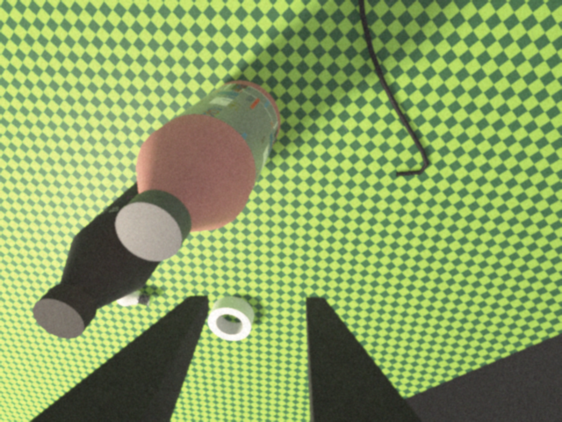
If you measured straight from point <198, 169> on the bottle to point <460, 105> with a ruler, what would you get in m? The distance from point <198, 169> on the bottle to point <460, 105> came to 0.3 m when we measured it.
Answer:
The direct distance between point <198, 169> on the bottle and point <460, 105> works out to 0.3 m.
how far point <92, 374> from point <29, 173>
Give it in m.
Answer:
The direct distance between point <92, 374> and point <29, 173> works out to 0.51 m.
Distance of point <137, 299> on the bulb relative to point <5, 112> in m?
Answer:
In the real scene, point <137, 299> on the bulb and point <5, 112> are separated by 0.302 m, point to point.
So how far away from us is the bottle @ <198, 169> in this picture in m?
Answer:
In camera coordinates, the bottle @ <198, 169> has a depth of 0.249 m.
